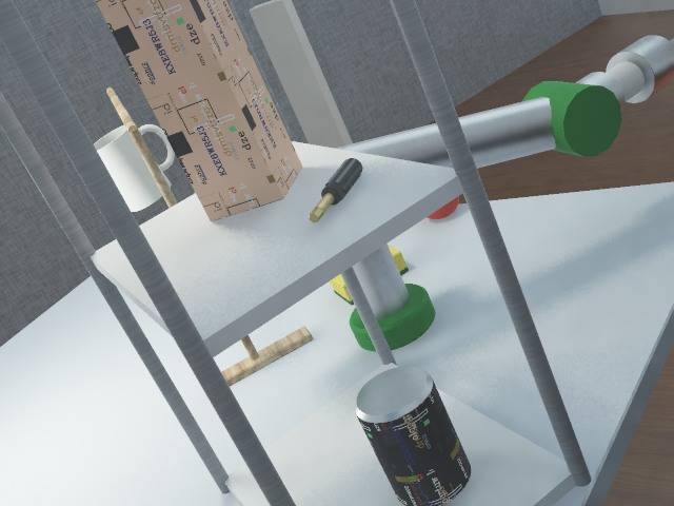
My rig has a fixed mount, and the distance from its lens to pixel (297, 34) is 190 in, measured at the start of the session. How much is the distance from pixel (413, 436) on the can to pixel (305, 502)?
9 in
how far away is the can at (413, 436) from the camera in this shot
39 in
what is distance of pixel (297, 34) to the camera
190 in
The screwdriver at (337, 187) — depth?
36 in
